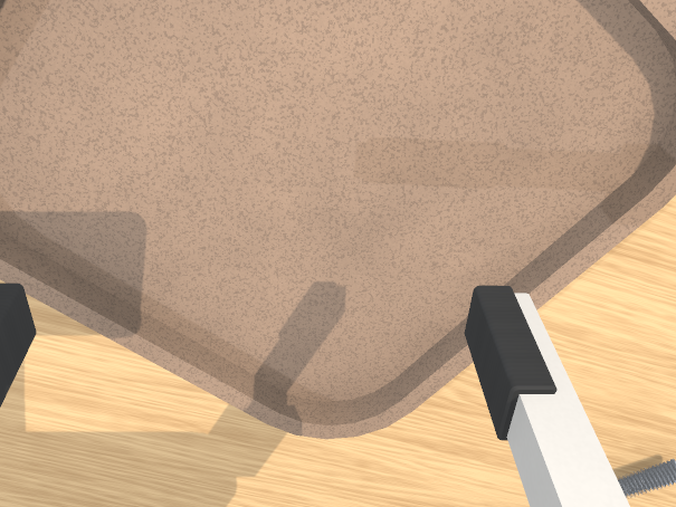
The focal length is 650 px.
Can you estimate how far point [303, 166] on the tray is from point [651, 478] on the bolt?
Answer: roughly 20.3 cm
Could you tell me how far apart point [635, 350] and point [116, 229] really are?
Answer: roughly 19.8 cm
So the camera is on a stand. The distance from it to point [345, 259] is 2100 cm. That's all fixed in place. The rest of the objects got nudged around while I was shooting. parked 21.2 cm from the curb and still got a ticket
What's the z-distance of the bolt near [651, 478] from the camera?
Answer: roughly 27.9 cm
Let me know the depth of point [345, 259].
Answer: That 2100 cm doesn't fit this picture. I'd estimate 22.3 cm.
